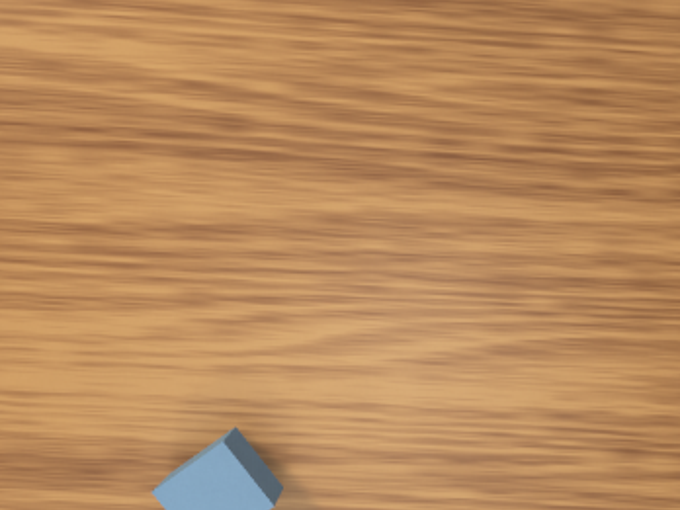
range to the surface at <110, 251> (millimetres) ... 237
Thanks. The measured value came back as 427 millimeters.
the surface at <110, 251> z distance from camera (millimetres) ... 427
